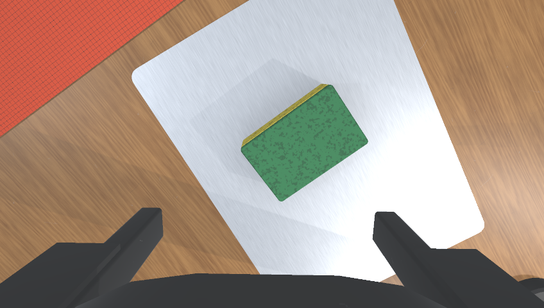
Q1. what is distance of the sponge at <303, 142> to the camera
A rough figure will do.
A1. 29 cm

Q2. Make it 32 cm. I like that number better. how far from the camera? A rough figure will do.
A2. 29 cm

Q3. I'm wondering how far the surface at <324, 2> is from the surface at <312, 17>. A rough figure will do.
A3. 2 cm

